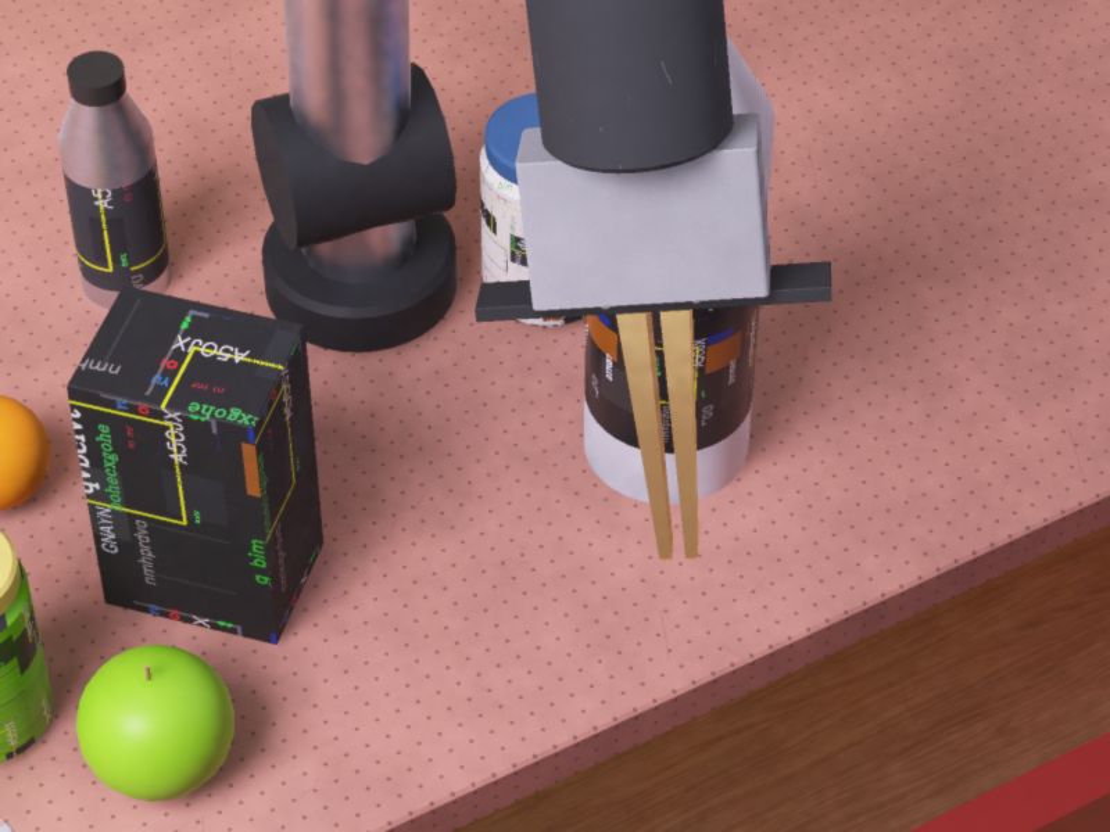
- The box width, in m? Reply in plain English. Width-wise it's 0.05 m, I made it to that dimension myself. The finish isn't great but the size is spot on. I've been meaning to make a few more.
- 0.05 m, as you mentioned.
